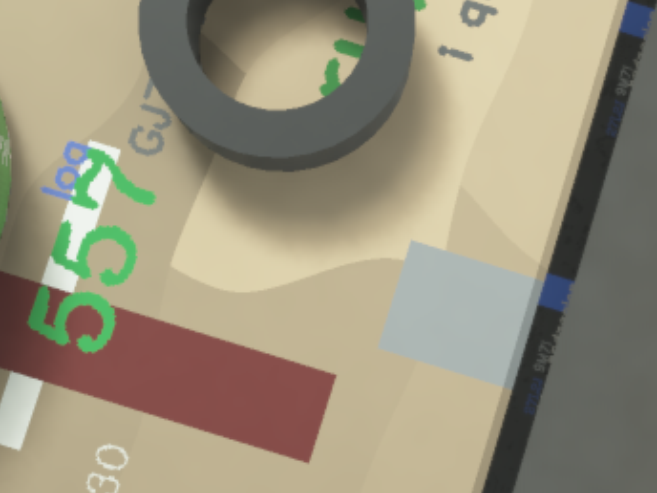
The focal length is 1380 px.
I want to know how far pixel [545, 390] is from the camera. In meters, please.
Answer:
1.13 m
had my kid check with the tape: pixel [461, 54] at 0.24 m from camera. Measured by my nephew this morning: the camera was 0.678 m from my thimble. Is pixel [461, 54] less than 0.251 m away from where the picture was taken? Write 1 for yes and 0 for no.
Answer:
1
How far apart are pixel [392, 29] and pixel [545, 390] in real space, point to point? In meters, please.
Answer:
0.839 m
